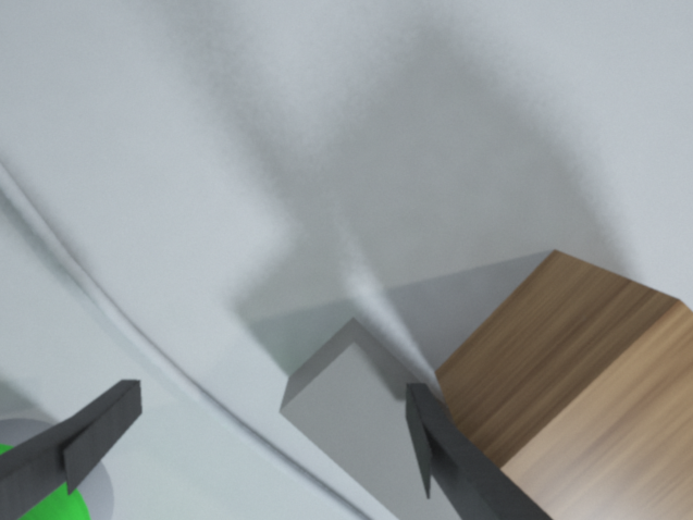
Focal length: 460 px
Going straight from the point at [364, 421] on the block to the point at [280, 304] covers 4.7 cm.
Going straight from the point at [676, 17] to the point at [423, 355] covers 12.9 cm.
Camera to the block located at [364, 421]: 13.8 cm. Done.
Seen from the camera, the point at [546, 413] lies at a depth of 10.2 cm.
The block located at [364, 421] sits 13.8 cm from the camera.
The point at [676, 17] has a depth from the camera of 13.6 cm.
